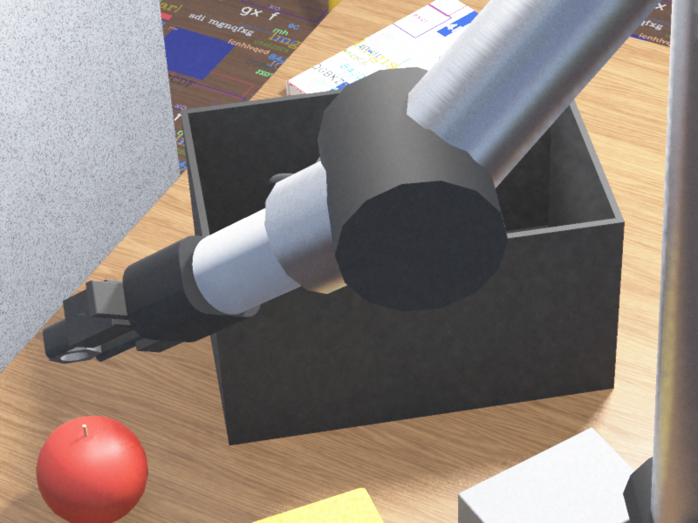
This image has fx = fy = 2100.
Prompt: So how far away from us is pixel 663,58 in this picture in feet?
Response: 6.4

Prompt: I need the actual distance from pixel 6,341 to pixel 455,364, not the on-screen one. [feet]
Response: 2.5

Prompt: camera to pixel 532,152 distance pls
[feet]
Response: 5.6

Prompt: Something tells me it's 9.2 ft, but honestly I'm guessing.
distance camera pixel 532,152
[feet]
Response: 5.6

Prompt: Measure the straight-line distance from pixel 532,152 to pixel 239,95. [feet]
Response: 4.4

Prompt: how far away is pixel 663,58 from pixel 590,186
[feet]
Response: 1.3

